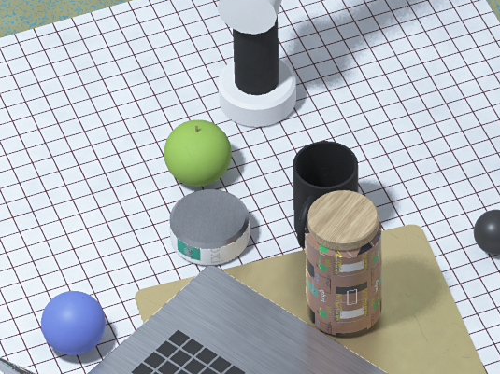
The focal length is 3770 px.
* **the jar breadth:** 0.08 m
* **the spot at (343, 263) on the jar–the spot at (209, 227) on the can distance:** 0.21 m
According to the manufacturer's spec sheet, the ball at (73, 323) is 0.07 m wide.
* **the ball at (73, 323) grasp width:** 0.07 m
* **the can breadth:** 0.09 m
